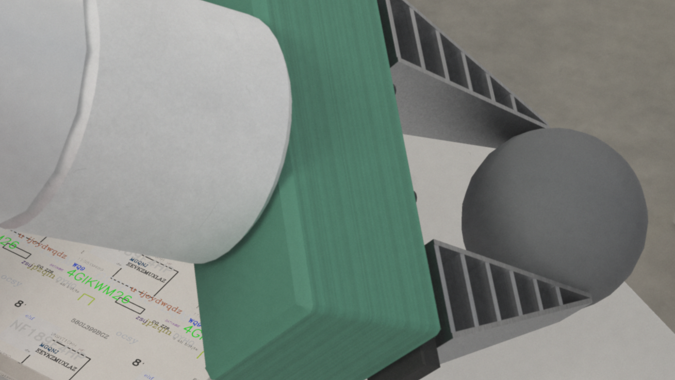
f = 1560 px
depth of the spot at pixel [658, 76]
~247.1 cm.
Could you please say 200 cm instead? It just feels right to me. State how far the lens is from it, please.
~247.1 cm.
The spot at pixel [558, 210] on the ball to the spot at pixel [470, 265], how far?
~3.9 cm.
